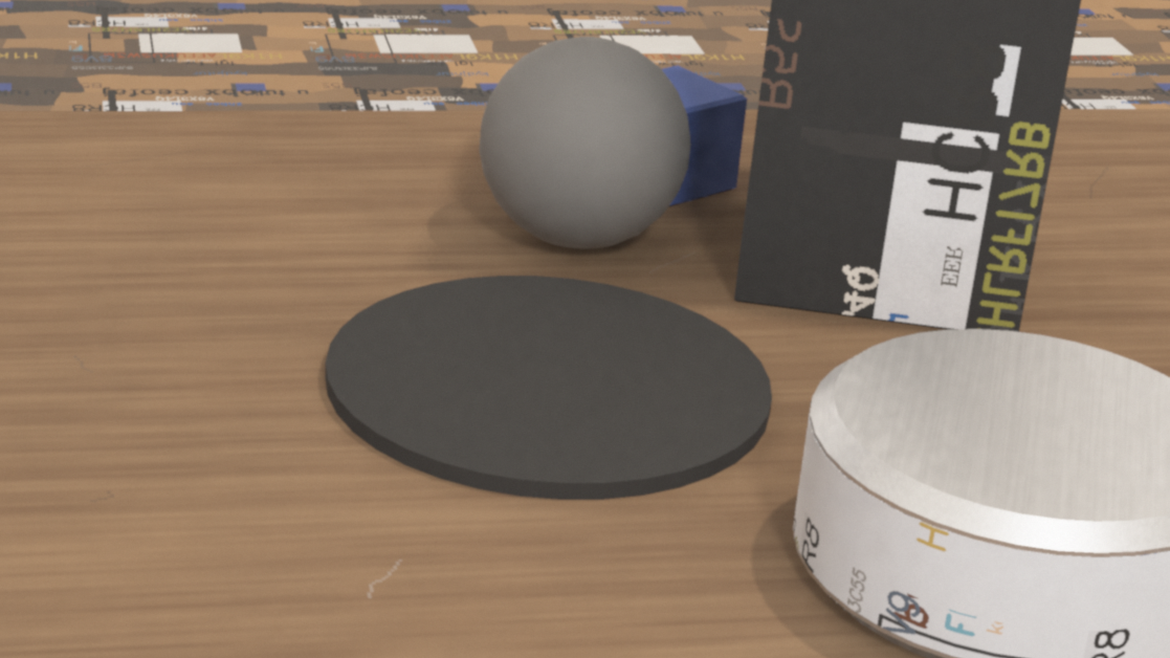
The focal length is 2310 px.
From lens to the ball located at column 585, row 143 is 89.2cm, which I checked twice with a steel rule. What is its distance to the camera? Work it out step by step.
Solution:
Depth = 89.2 cm (given)
So the depth is 89.2 cm.
